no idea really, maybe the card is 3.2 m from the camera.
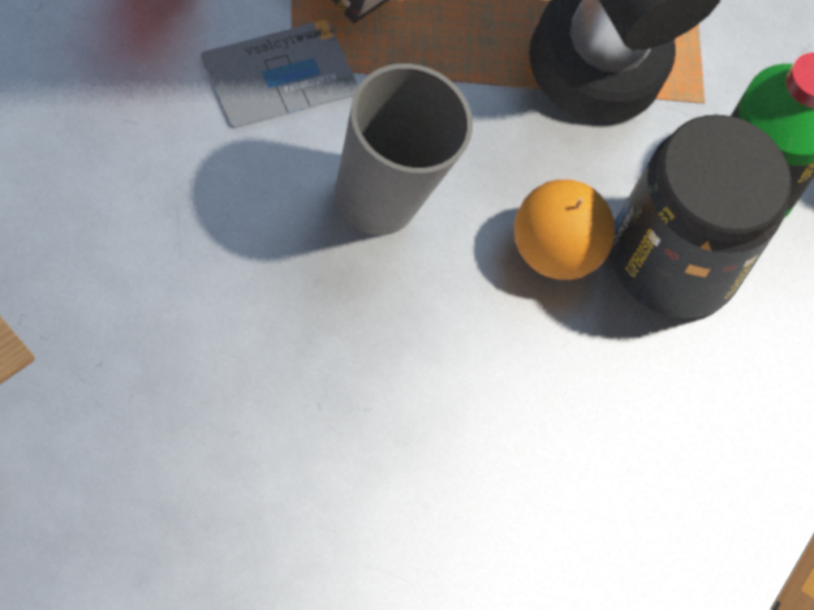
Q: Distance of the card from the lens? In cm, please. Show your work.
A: Real span ≈ 8.4 cm
Opposite edges: (216, 90), (343, 55)
Apparent span = √((343 - 216)² + (90 - 55)²) = 132 px
Focal length ≈ 3800 px
Depth = focal length × real span / apparent span = 3800 × 8.4 / 132 = 241.8 cm
